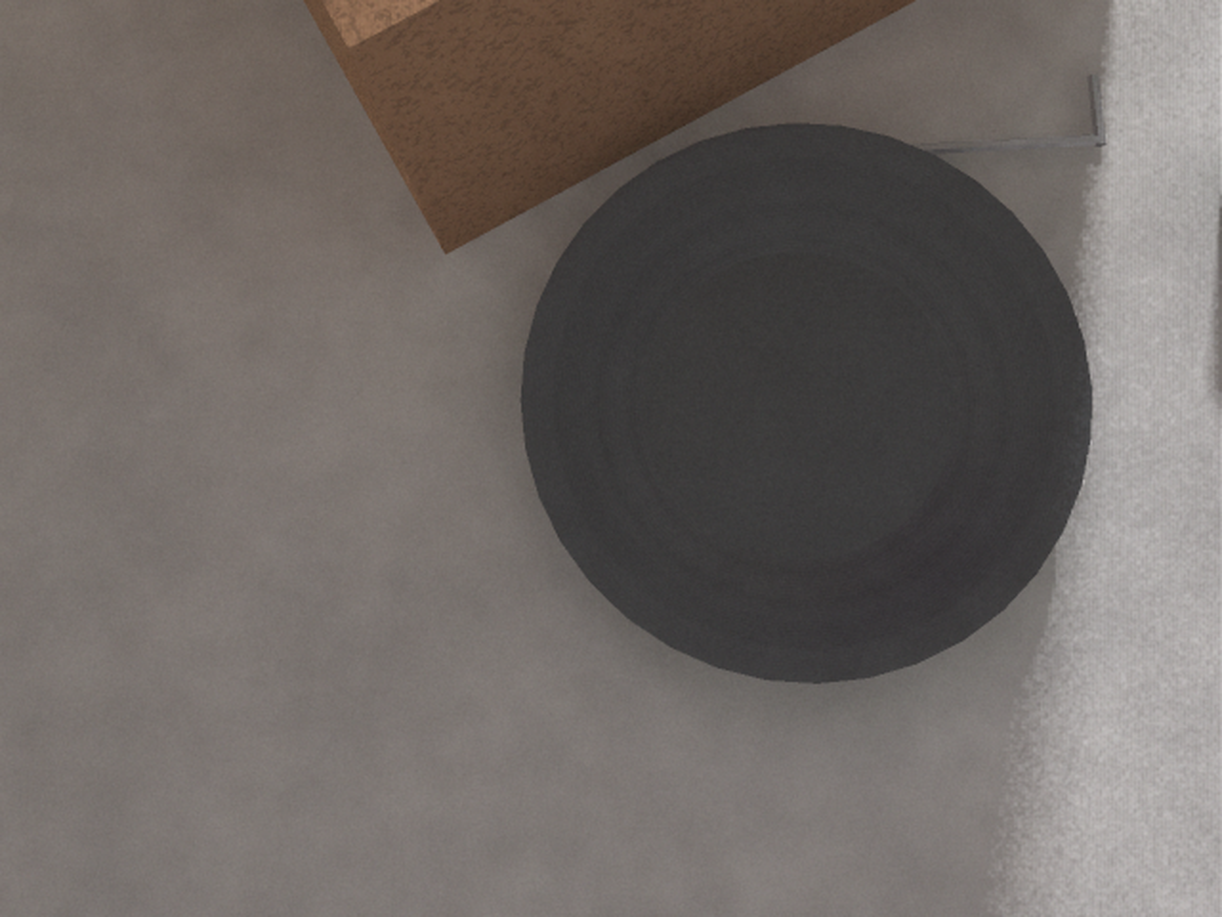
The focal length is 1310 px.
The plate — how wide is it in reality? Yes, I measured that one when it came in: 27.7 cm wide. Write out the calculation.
Physical span ≈ 27.7 cm, as given
So the width is 27.7 cm.
